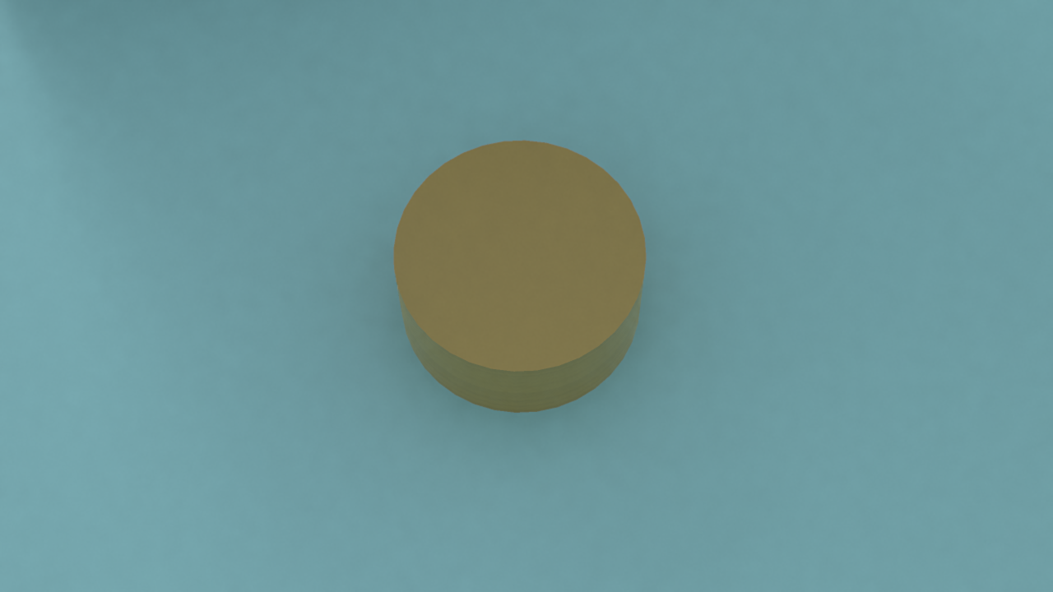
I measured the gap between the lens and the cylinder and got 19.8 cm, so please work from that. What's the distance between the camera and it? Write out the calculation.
Depth = 19.8 cm, as given
There's nothing to calculate: the depth is 19.8 cm.
